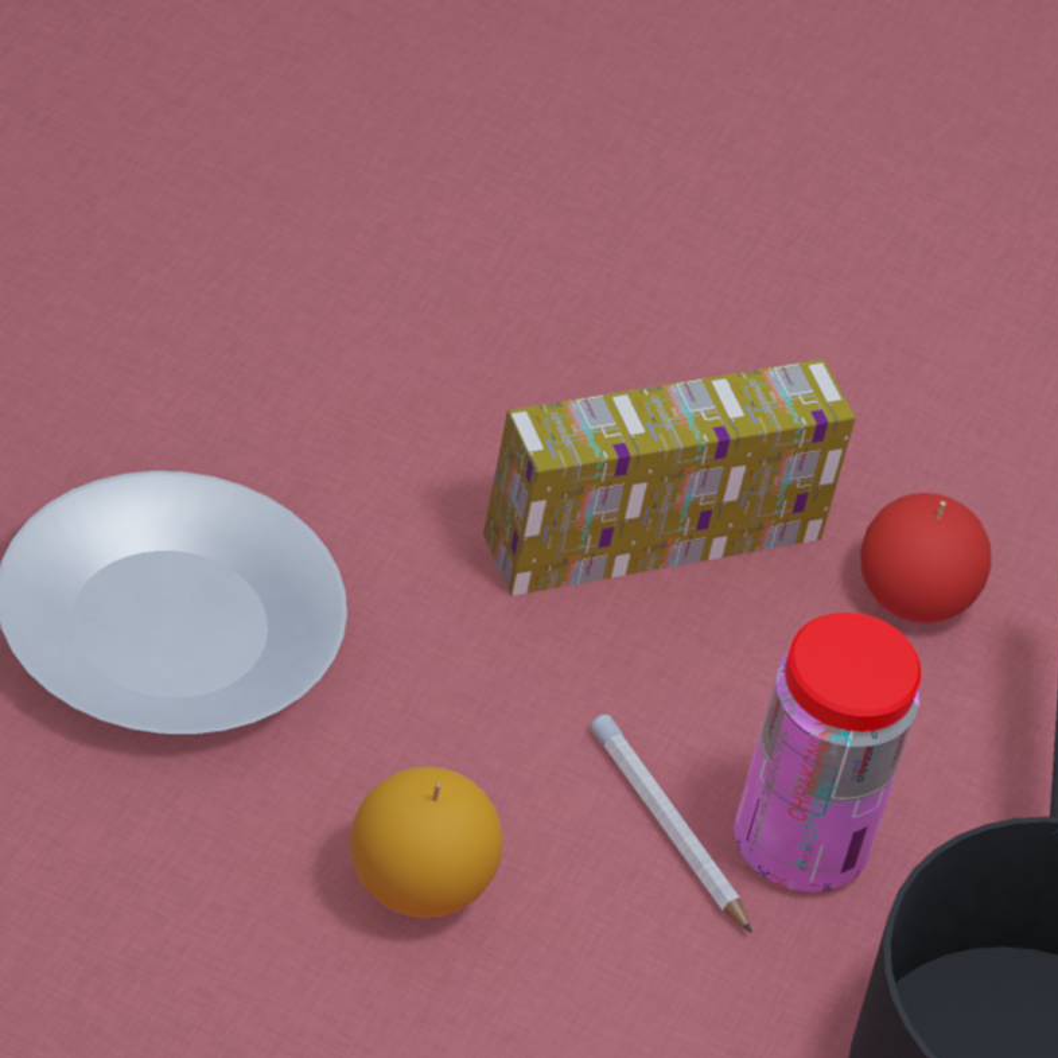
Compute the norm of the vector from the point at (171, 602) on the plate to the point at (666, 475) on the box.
approx. 0.24 meters
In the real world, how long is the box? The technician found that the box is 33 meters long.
It looks closer to 0.18 meters, so I'd double-check that 33 meters.
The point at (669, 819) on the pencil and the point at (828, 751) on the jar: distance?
approx. 0.11 meters
